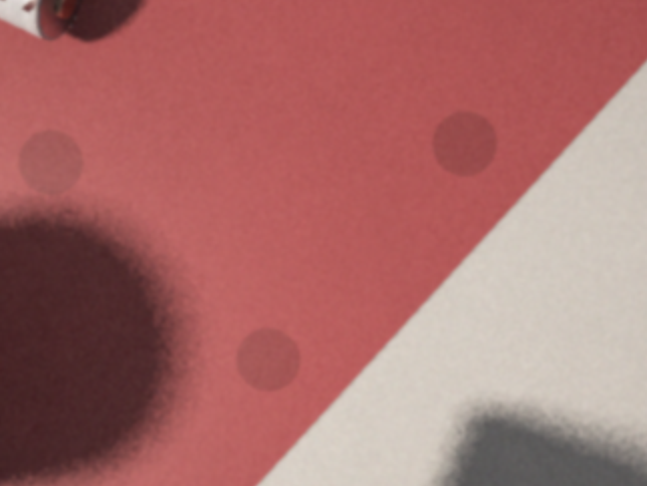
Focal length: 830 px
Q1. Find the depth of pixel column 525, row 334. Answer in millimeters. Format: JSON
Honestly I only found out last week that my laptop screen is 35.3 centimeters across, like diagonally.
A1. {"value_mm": 152}

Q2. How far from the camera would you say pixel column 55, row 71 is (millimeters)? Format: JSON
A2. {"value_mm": 165}

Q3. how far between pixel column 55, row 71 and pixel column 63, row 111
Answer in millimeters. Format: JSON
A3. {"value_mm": 8}

